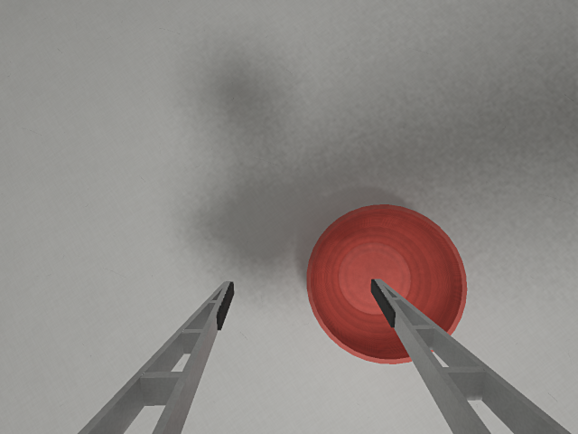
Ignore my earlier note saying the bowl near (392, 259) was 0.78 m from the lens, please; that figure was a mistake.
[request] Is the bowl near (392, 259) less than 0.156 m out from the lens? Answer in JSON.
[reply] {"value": false}
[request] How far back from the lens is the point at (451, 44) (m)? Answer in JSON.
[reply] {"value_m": 0.271}
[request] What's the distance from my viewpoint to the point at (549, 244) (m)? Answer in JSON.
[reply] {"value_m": 0.241}
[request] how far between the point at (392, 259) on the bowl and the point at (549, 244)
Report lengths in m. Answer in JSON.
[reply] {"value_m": 0.123}
